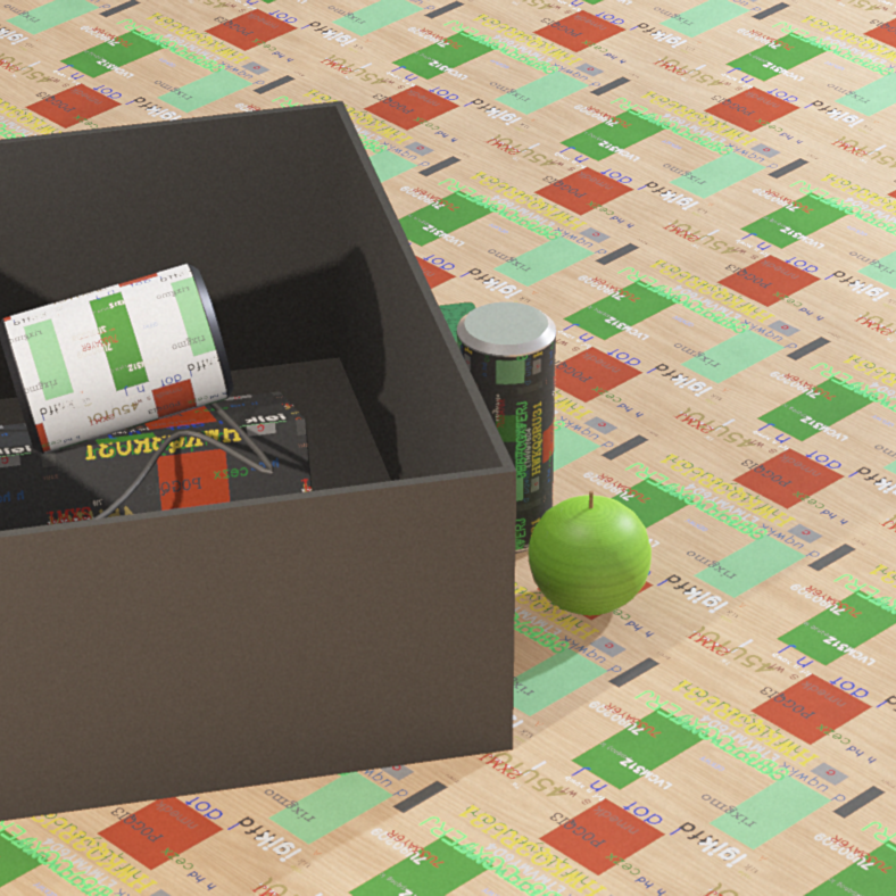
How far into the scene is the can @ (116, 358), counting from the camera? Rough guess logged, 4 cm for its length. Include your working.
Actual span ≈ 10.9 cm
Edge pixels: (14, 389), (217, 328)
Span in pixels = √((217 − 14)² + (389 − 328)²) = 212 px
Focal length ≈ 4310 px
Distance from the camera = focal length × actual span / span in pixels = 4310 × 10.9 / 212 = 221.6 cm
